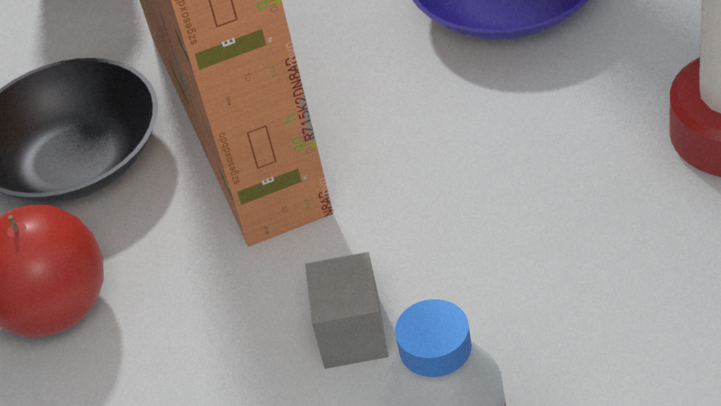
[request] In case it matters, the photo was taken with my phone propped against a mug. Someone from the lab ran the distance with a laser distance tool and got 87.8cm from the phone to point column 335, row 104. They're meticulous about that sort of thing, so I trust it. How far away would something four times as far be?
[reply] 351.2cm
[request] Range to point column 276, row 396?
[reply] 73.5cm
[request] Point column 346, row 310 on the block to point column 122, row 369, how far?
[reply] 13.2cm
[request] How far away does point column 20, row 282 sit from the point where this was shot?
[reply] 73.9cm
